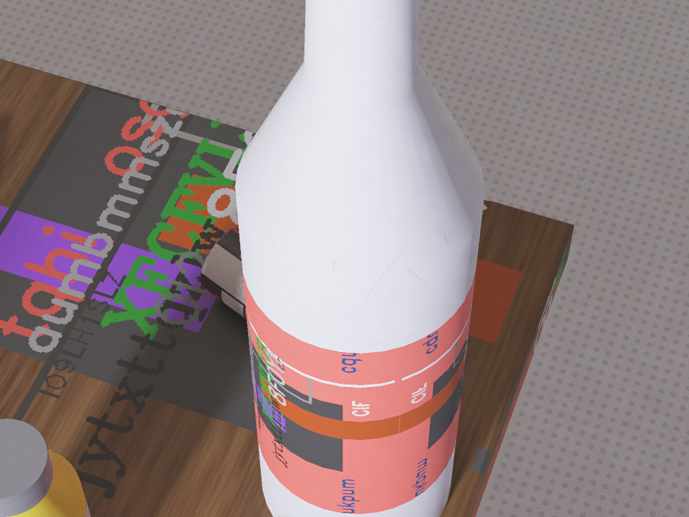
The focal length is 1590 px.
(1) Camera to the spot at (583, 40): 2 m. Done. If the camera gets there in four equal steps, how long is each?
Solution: 0.5 m
